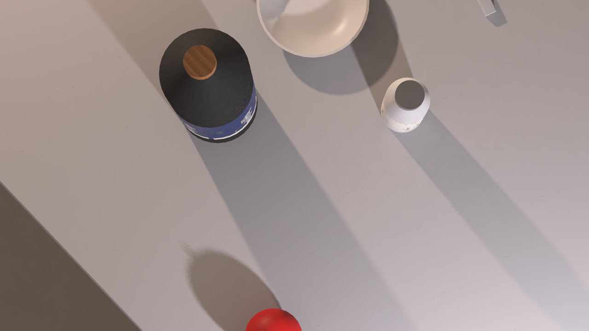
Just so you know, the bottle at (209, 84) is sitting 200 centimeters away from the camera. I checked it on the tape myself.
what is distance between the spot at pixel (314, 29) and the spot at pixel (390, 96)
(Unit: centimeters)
20 centimeters

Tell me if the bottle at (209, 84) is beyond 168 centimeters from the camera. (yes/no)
Yes

